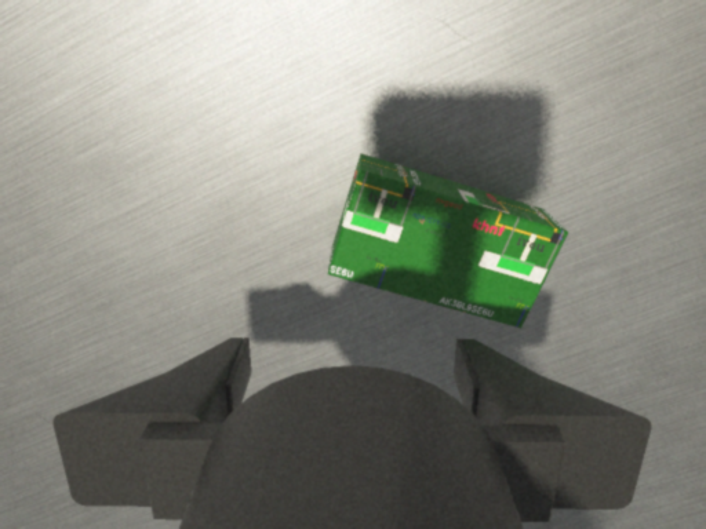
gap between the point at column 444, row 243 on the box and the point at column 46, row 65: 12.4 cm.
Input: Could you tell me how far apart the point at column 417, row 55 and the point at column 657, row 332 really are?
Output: 12.4 cm
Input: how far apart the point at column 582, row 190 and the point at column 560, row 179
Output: 0.8 cm
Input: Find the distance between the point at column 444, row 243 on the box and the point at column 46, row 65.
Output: 12.4 cm
